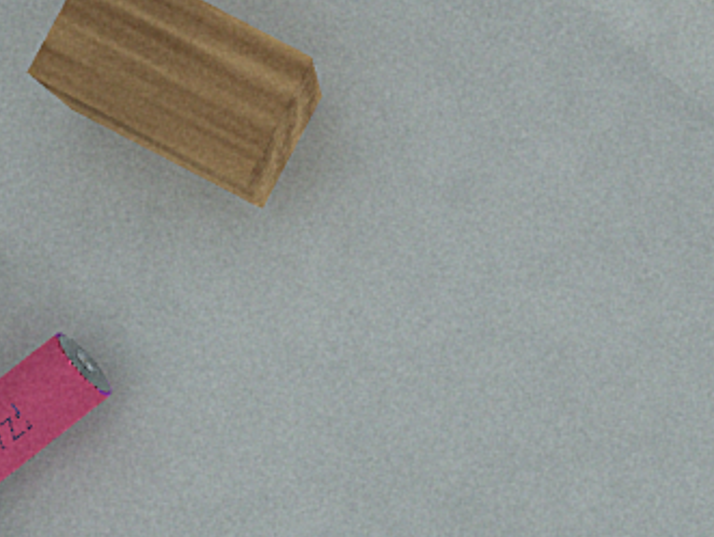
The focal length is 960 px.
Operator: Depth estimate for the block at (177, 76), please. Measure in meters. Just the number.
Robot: 0.208
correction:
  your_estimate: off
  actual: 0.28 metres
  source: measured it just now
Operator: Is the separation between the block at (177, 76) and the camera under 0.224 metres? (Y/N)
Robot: N
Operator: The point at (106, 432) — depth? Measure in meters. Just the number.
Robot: 0.307
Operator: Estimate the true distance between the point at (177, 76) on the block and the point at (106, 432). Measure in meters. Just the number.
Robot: 0.113
